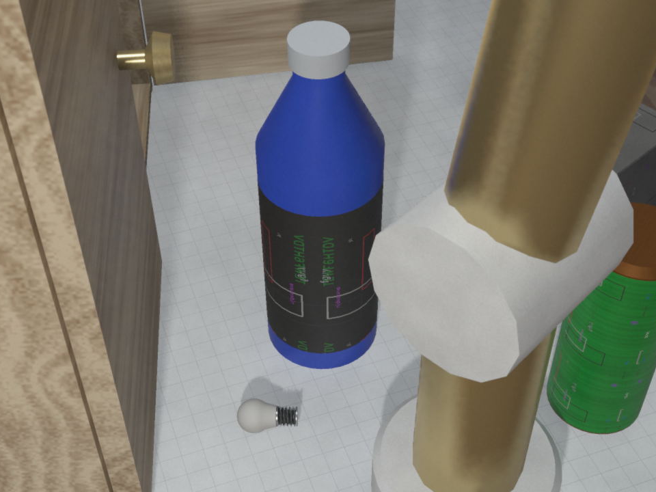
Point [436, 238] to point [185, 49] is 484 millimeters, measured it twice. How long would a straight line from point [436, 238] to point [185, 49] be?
484 millimeters
